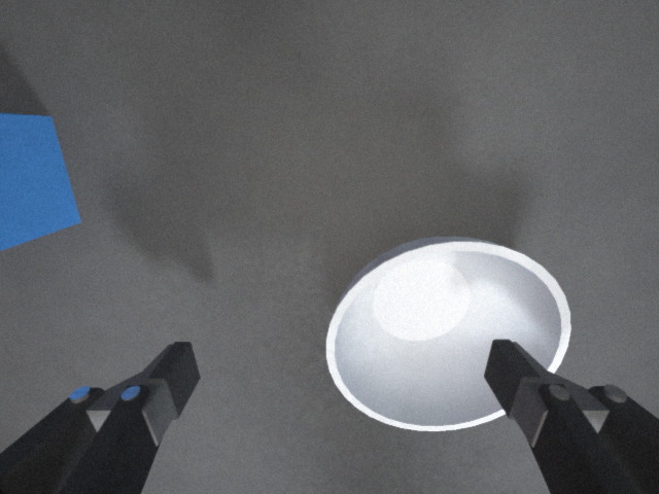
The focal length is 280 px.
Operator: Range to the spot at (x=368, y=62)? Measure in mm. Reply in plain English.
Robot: Around 99 mm.
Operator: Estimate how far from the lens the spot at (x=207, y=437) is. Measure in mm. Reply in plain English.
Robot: About 180 mm from the camera.
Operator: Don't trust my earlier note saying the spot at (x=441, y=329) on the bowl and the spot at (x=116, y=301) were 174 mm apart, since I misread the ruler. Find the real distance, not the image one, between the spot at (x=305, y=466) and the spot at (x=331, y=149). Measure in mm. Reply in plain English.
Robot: Close to 202 mm.
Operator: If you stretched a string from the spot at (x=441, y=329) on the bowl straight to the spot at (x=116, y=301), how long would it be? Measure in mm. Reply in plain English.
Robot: Roughly 162 mm in a straight line.
